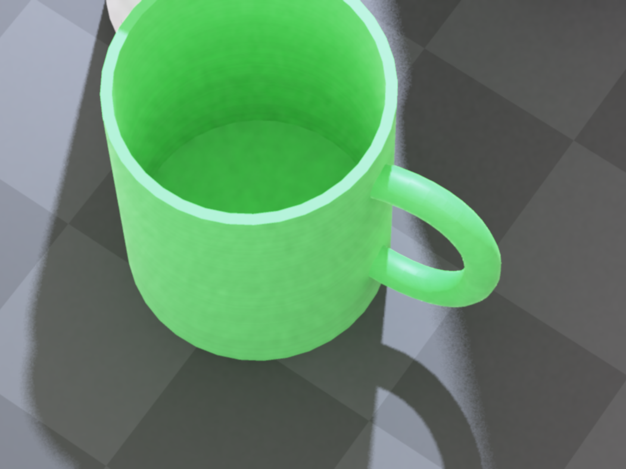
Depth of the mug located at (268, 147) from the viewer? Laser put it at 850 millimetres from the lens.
850 millimetres
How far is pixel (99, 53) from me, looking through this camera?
867 millimetres
